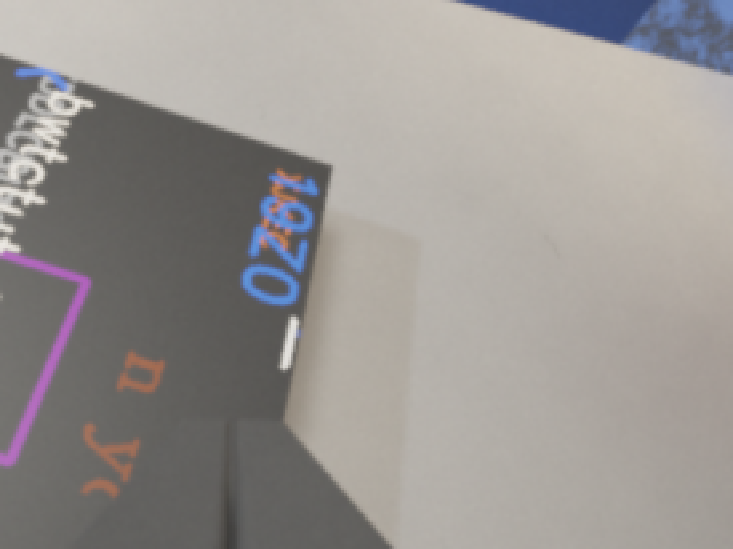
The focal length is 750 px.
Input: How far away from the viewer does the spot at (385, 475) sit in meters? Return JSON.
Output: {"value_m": 0.15}
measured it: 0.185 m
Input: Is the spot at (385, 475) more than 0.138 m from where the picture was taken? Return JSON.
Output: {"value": true}
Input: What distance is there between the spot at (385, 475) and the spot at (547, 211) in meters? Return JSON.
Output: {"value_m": 0.114}
